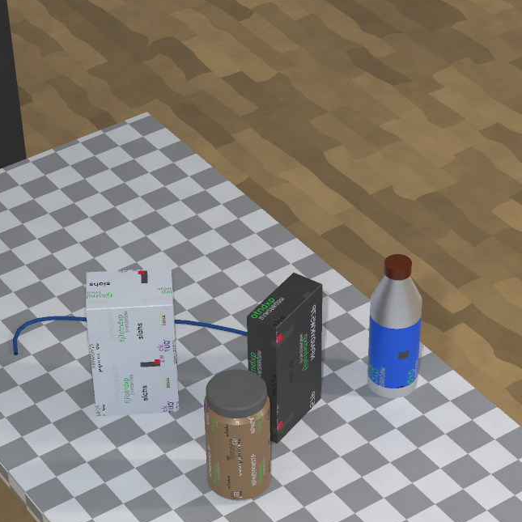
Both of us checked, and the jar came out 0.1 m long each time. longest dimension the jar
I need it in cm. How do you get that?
True size ≈ 10.0 cm (your figure)
So the length is 10.0 cm.
